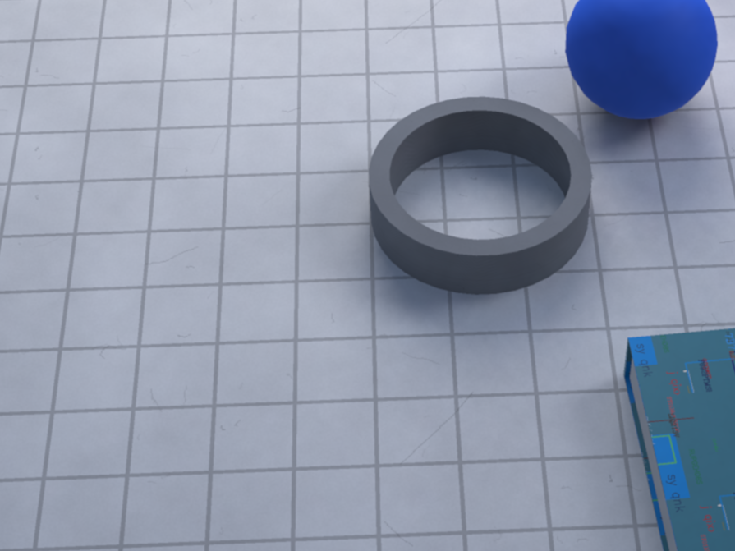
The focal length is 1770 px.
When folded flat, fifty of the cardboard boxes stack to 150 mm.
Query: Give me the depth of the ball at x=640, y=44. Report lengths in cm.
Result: 74.2 cm
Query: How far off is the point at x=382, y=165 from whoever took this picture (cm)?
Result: 74.4 cm
